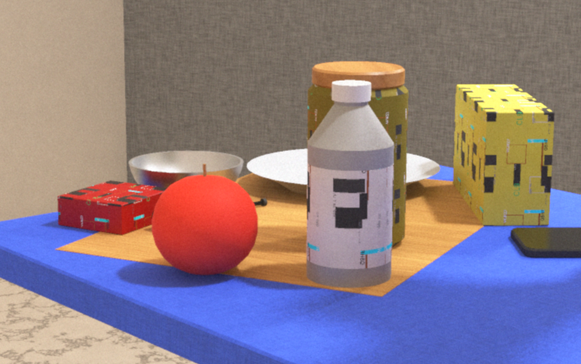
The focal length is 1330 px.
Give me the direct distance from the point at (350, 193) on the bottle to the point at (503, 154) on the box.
0.248 meters
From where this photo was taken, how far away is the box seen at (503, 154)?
1.206 meters
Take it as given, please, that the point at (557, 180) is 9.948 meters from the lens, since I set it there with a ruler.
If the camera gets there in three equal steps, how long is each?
3.316 meters
